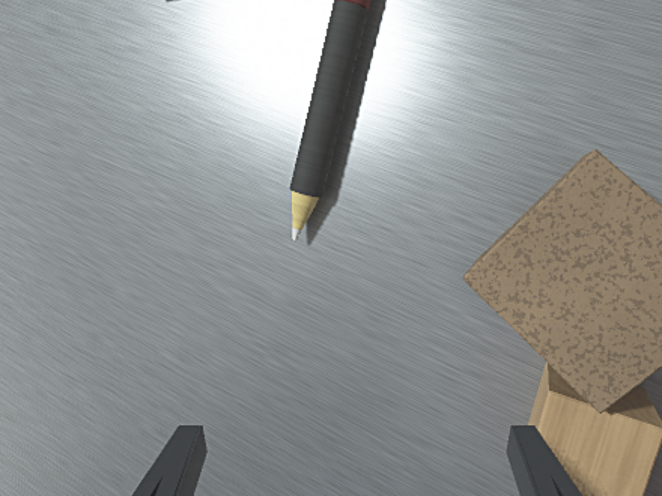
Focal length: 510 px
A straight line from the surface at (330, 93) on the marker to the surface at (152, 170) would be 5.5 inches long.
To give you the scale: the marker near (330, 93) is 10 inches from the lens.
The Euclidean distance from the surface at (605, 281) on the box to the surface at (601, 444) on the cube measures 2.7 inches.
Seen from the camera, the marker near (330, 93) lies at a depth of 10 inches.
